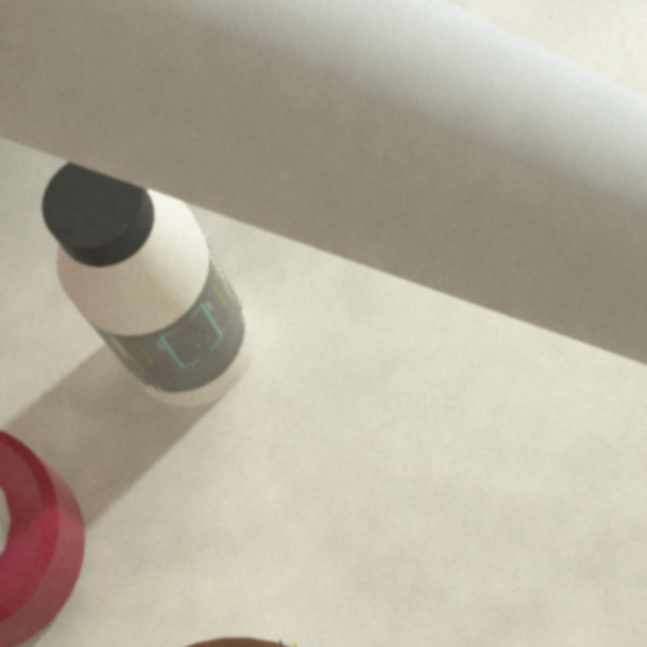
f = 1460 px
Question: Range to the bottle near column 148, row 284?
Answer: About 0.431 m

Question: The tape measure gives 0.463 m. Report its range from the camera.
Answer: 0.463 m

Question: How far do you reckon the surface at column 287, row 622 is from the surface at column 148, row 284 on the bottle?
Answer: About 0.134 m

